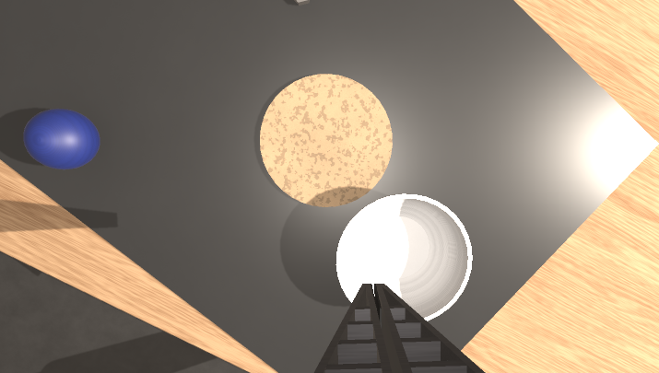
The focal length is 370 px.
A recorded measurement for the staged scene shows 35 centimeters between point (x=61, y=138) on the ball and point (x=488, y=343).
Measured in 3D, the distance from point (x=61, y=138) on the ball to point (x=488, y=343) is 35 centimeters.
